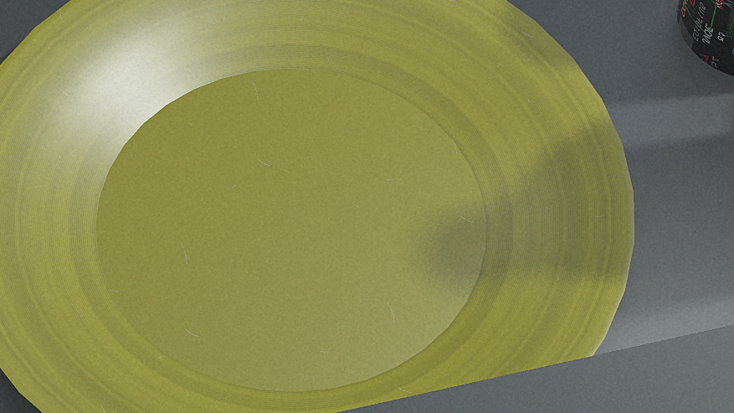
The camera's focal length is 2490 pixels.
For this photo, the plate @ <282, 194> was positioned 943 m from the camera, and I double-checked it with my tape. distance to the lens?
I think there's been a mix-up: it looks like 943mm, not 943 m.

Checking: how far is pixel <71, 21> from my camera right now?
967mm.

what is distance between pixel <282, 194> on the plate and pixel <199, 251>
40mm.

